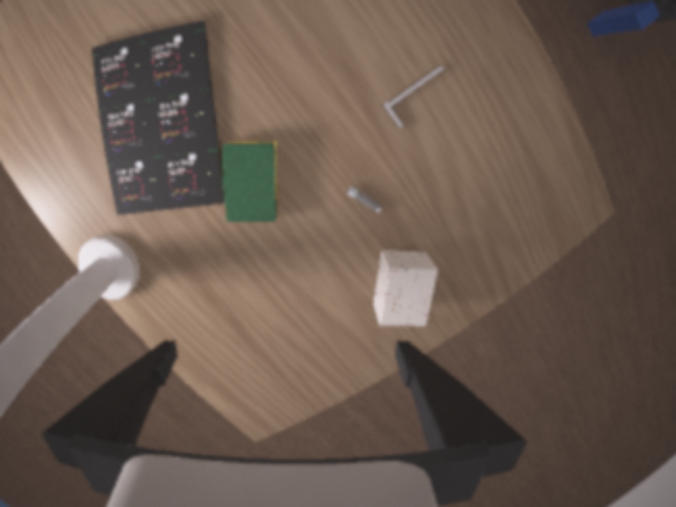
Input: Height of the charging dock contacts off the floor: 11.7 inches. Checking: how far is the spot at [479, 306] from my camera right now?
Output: 20.8 inches
